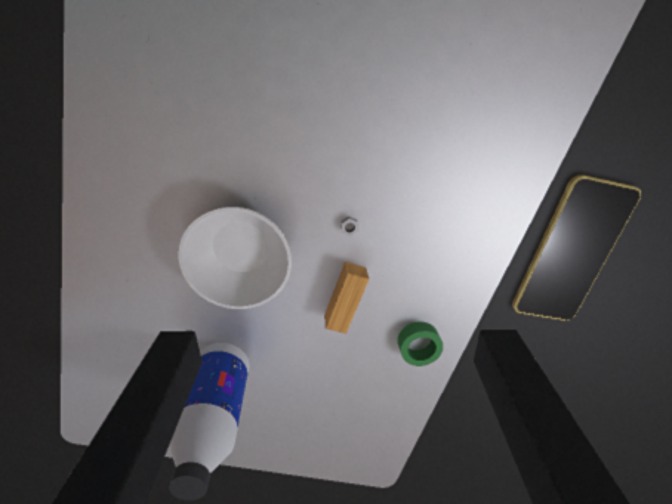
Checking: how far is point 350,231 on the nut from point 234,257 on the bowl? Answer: Around 118 millimeters.
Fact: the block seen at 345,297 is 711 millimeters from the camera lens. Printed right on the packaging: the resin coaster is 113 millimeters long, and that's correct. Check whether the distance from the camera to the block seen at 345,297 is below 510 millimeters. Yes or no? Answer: No.
